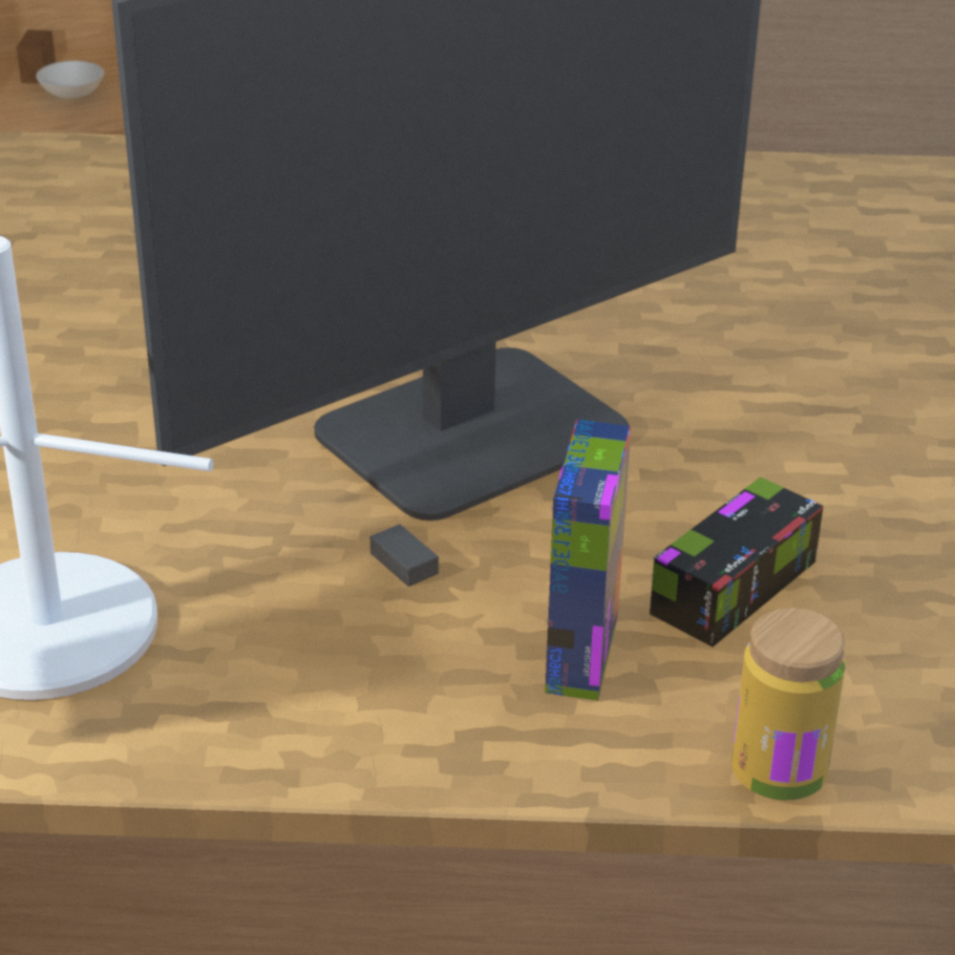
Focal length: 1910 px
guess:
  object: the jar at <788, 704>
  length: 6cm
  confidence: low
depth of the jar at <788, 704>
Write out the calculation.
Actual size: about 12.4 cm
Edge pixels: (777, 800), (801, 608)
Size in the image = sqrt((801 - 777)^2 + (800 - 608)^2) = 193 px
Depth = focal length * actual size / size in the image = 1910 * 12.4 / 193 = 122.7 cm
